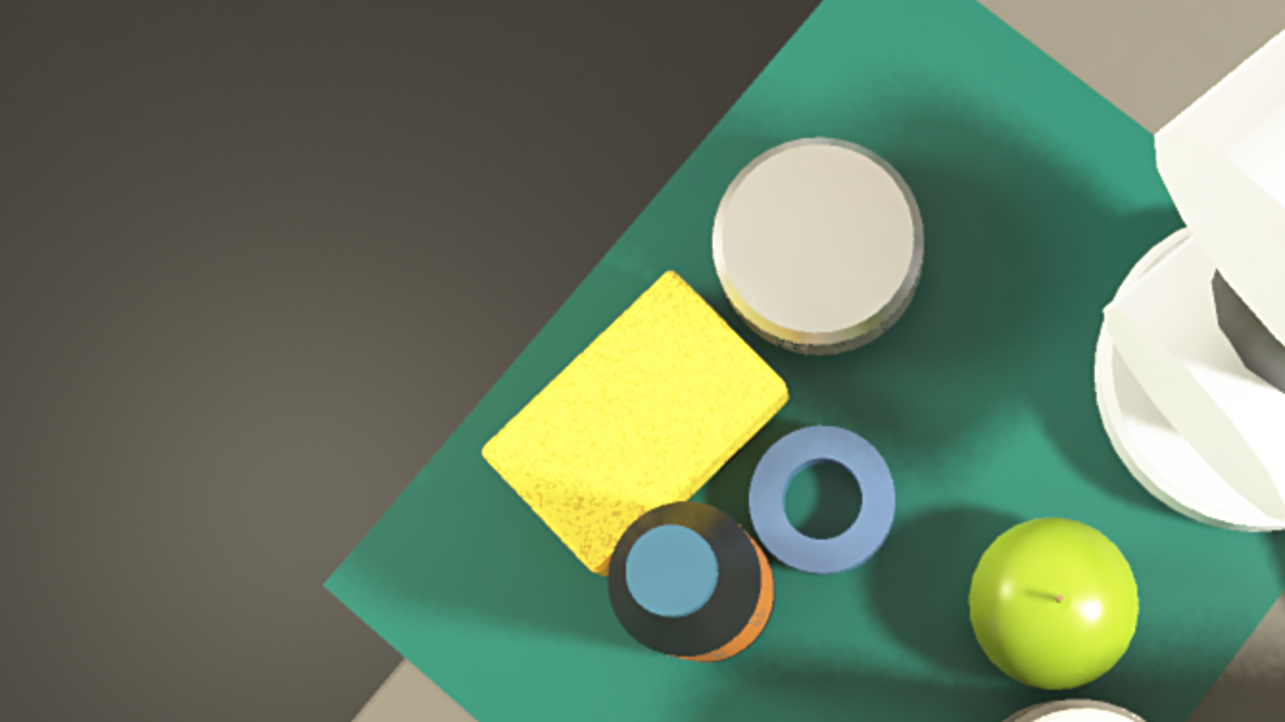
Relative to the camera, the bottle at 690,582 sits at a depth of 74 cm.
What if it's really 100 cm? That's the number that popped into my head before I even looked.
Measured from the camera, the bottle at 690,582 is 74 cm away.
